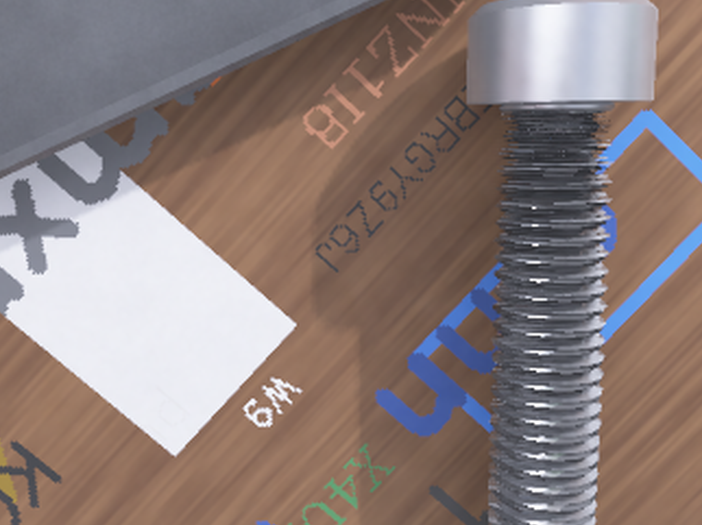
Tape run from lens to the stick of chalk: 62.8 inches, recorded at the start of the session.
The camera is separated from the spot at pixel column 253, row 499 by 6.3 inches.
